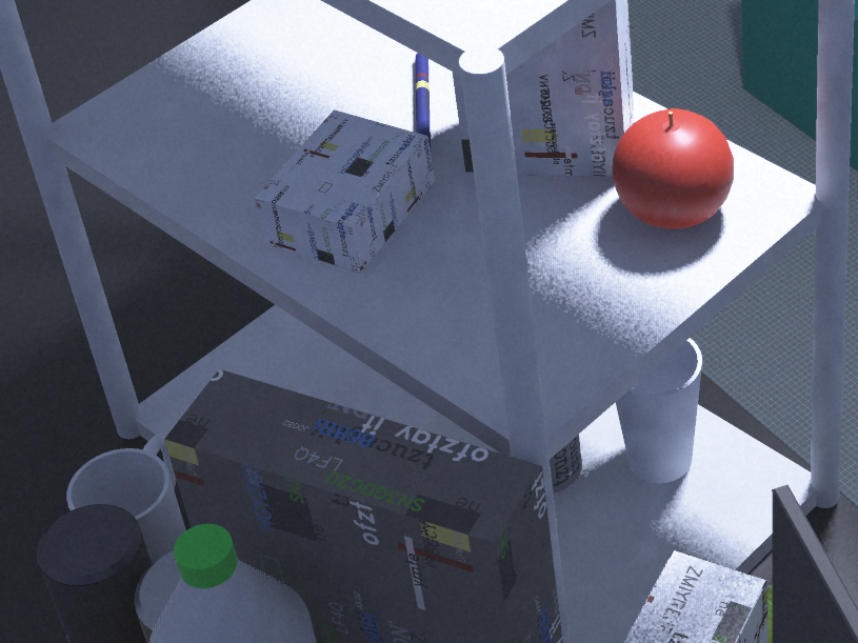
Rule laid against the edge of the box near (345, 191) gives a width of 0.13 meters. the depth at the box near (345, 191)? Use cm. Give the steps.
Physical span = 13.0 cm, as given
Opposite edges: (294, 252), (395, 127)
Apparent span = sqrt((395 - 294)**2 + (252 - 127)**2) = 161 px
Focal length ~ 2060 px
Depth = focal length * physical span / apparent span = 2060 * 13.0 / 161 = 166.3 cm
